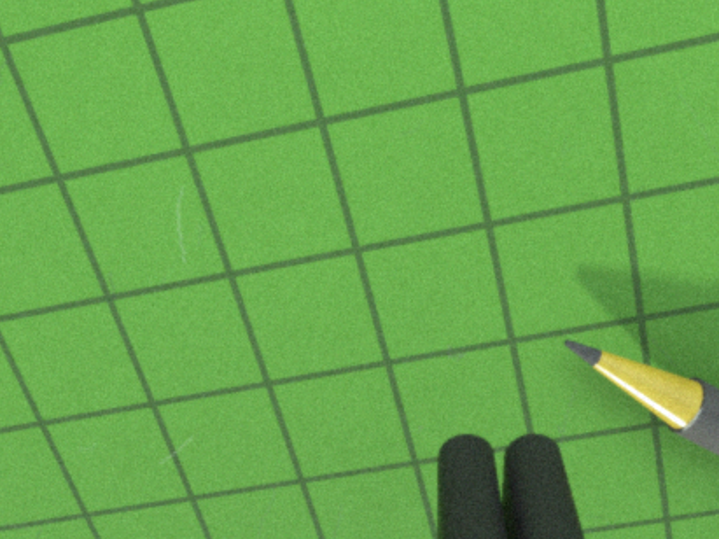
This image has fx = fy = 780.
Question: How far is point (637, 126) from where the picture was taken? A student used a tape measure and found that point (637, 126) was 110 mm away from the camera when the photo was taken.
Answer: 110 mm.

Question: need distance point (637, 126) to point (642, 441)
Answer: 56 mm.

